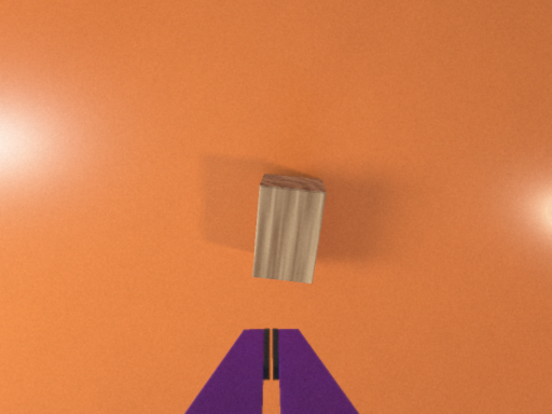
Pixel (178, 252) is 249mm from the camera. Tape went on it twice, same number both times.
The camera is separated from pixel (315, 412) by 71mm.
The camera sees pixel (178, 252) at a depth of 249mm.
